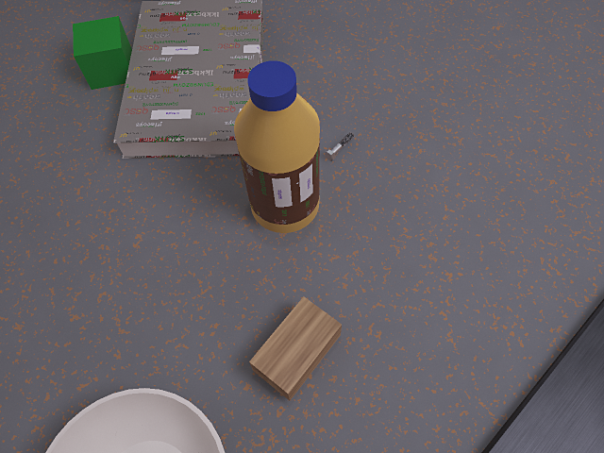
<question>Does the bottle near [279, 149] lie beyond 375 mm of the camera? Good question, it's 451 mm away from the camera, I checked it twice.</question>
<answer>yes</answer>
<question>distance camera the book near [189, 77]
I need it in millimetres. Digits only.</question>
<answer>643</answer>
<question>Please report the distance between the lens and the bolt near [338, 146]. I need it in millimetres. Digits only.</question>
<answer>616</answer>
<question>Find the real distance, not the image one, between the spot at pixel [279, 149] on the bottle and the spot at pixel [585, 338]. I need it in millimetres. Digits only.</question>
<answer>334</answer>
